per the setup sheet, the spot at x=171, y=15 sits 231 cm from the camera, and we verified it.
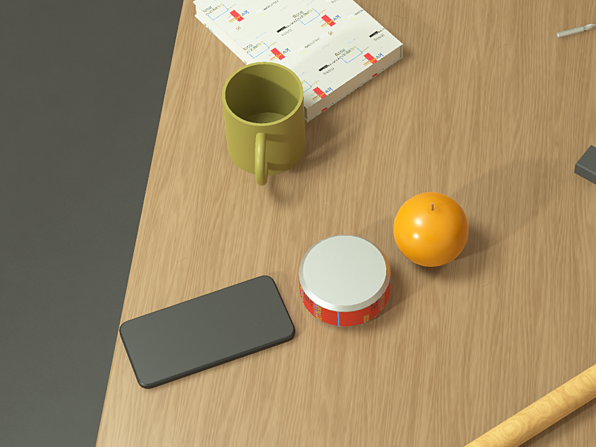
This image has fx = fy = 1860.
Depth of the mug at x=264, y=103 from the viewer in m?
1.46 m
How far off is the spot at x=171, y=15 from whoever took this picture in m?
2.31 m
